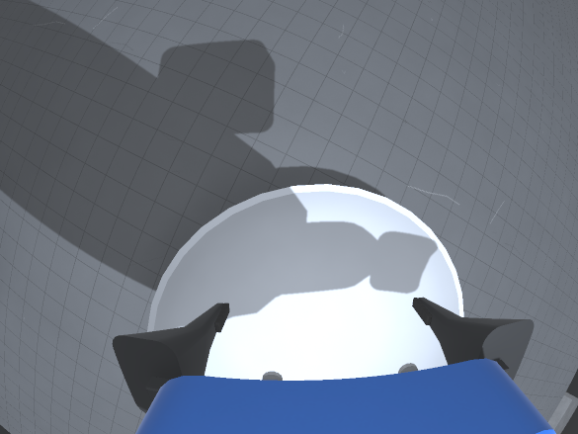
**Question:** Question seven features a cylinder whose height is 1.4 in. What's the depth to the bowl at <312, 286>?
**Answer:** ~6.1 in

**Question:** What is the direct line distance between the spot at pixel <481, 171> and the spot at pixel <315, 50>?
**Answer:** ~5.4 in

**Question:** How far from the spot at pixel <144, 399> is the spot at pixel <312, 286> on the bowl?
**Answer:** ~4.1 in

